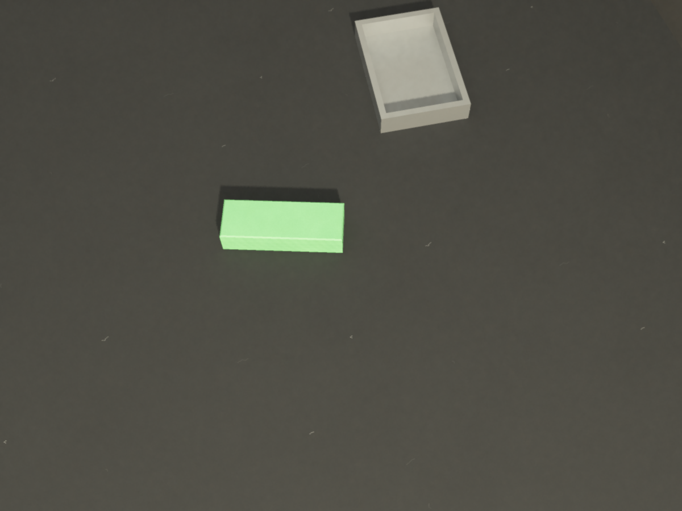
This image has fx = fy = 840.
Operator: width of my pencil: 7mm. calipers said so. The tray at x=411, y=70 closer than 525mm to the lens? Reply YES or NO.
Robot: NO
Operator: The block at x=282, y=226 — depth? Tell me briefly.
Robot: The distance between the lens and the block at x=282, y=226 is 552mm.
